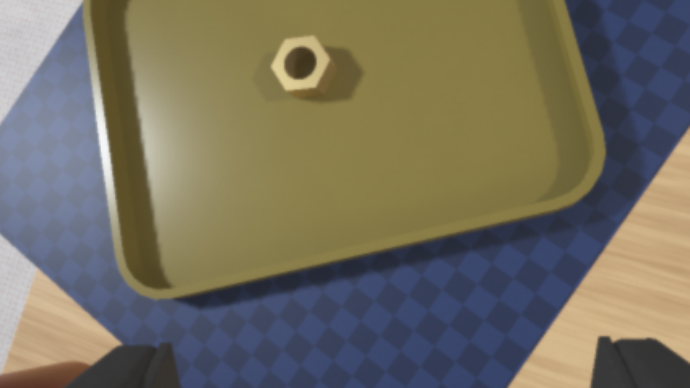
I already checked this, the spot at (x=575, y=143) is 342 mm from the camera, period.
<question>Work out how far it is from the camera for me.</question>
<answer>342 mm.</answer>
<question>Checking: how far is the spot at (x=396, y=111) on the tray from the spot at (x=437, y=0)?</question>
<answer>71 mm.</answer>
